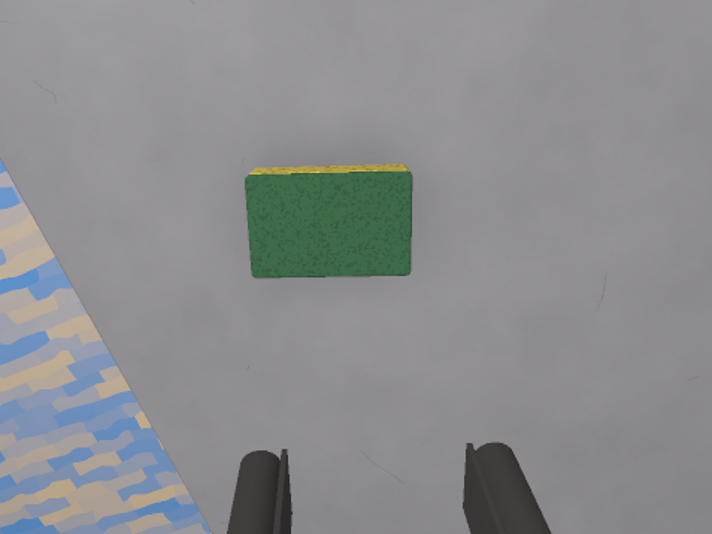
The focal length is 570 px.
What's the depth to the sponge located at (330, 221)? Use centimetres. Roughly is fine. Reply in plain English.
Roughly 32 centimetres.
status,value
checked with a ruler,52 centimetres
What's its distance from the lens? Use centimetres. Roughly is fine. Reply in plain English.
The camera is 52 centimetres from the sponge located at (330, 221).
